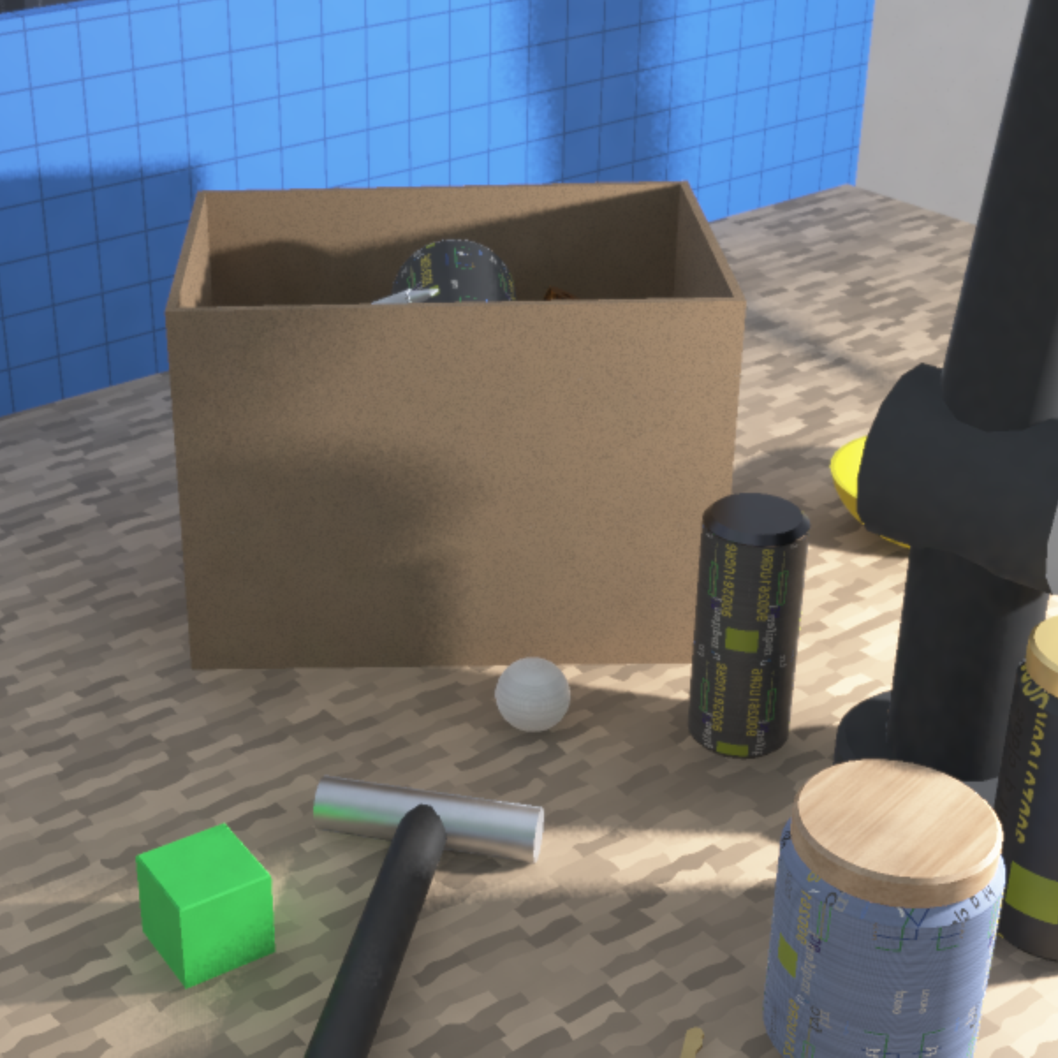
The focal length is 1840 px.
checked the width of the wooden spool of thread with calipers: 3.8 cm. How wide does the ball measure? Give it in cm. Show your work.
Depth: about 97.6 cm
Endpoints: (506, 668), (559, 721)
Span in pixels = sqrt((559 - 506)^2 + (721 - 668)^2) = 75 px
True span = depth * span in pixels / focal length = 97.6 * 75 / 1840 = 4.0 cm
